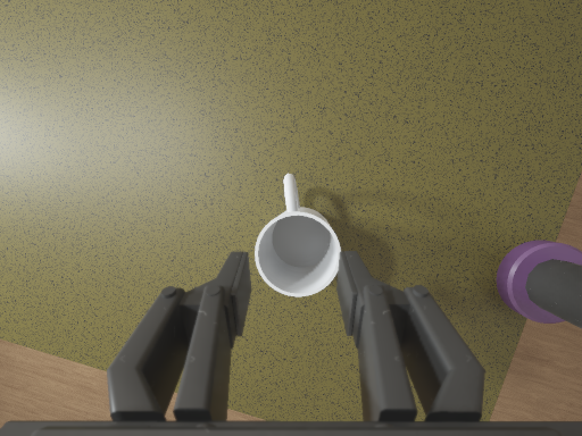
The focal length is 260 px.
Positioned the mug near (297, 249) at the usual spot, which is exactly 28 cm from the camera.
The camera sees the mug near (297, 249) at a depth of 28 cm.
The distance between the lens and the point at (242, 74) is 27 cm.
